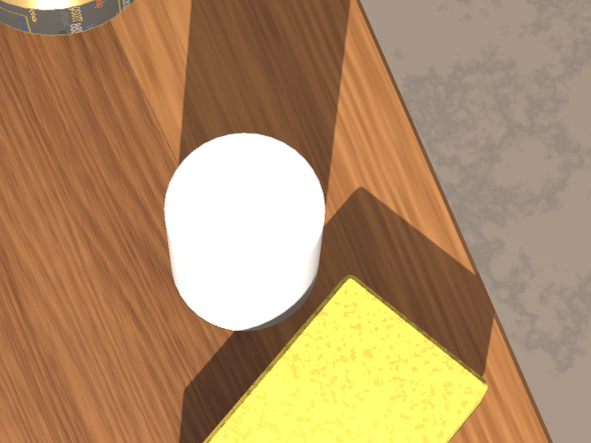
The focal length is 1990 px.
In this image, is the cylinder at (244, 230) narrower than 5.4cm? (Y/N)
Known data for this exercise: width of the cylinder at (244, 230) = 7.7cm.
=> N
